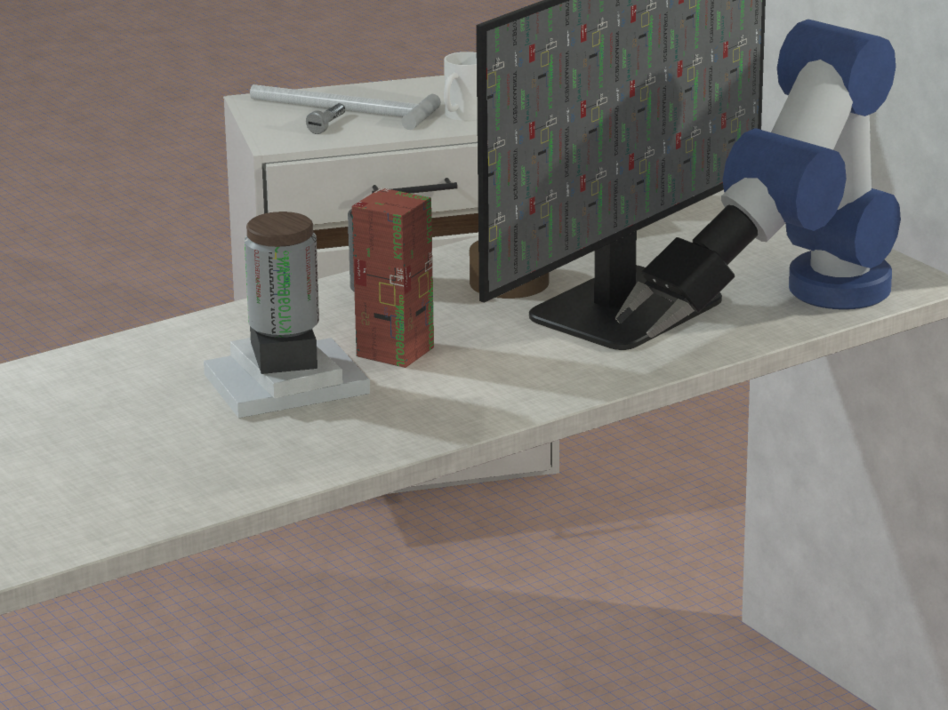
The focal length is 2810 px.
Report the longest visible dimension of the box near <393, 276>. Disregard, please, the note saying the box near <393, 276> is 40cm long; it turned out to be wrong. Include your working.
Depth ≈ 346.9 cm
Edges: (390, 189), (396, 365)
Size in the image = √((396 - 390)² + (365 - 189)²) = 176 px
Physical size = depth · size in the image / focal length = 346.9 · 176 / 2810 = 21.7 cm
